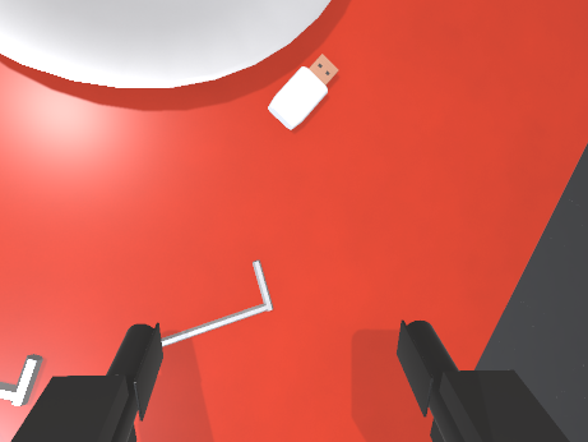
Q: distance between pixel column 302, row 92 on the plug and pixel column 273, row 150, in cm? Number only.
3
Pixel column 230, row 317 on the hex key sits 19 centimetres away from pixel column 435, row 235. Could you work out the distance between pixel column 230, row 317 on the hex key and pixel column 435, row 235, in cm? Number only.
19
